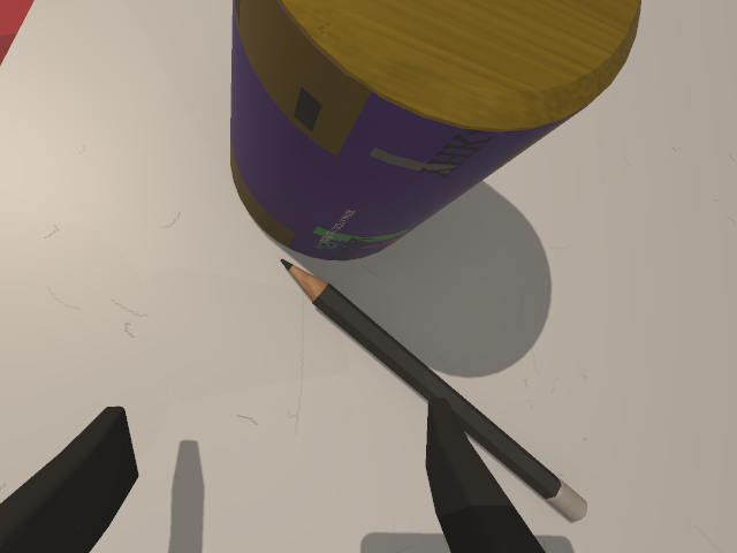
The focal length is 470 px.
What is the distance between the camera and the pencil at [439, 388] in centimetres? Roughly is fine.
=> 17
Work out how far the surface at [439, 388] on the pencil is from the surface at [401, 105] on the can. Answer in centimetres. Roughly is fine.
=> 12
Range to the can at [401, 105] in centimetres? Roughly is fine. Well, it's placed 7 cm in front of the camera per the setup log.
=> 7
